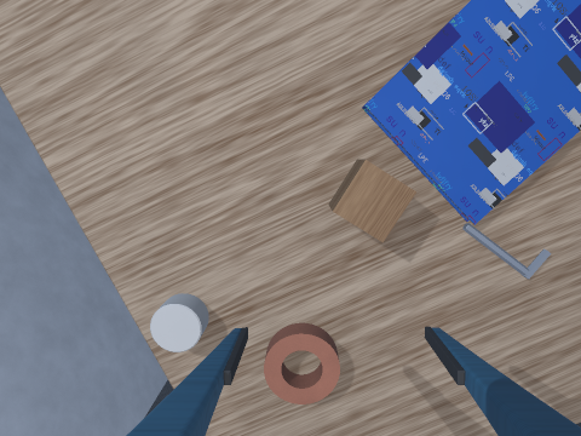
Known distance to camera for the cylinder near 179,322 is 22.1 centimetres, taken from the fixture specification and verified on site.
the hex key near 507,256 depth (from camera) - 22.2 centimetres
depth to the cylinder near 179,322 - 22.1 centimetres
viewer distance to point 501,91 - 20.2 centimetres
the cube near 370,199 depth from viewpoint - 19.3 centimetres
